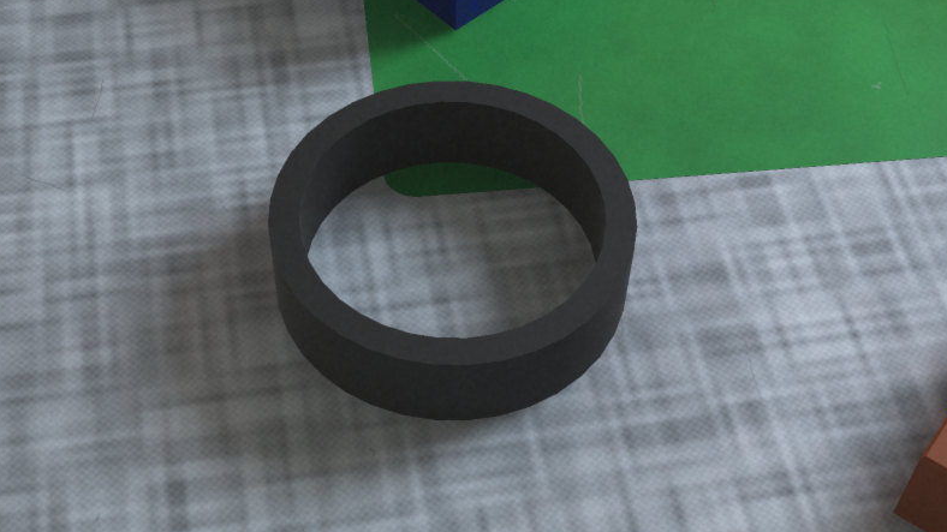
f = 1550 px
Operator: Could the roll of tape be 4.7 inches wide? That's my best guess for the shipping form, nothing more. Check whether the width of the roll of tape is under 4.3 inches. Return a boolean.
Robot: True
